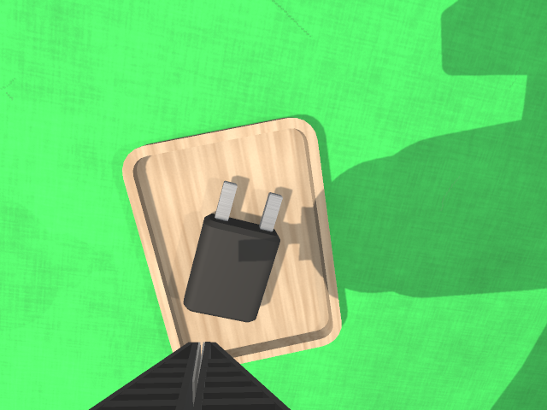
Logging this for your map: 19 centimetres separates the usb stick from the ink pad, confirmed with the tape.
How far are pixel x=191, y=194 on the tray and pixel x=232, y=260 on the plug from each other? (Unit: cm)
Approx. 3.8 centimetres
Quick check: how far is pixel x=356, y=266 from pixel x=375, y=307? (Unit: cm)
Approx. 2.9 centimetres
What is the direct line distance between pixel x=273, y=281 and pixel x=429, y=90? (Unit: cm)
Approx. 12.3 centimetres
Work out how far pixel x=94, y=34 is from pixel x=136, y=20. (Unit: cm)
Approx. 1.9 centimetres
